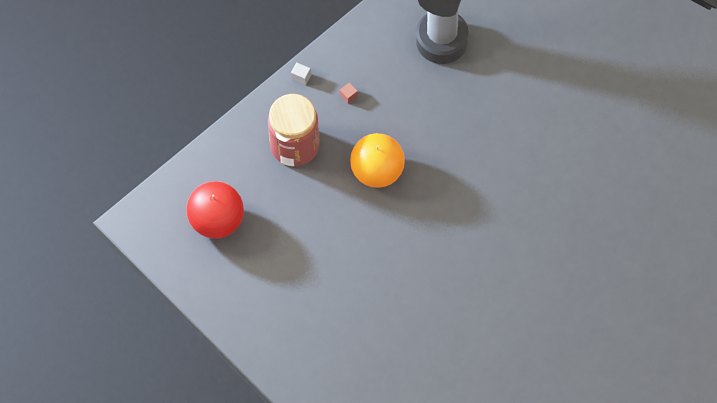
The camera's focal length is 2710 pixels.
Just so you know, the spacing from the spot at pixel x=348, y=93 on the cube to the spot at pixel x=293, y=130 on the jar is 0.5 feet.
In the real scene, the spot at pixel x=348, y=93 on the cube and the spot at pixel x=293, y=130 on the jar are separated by 0.5 feet, point to point.
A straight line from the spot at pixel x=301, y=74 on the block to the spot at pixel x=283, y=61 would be 2.5 feet long.
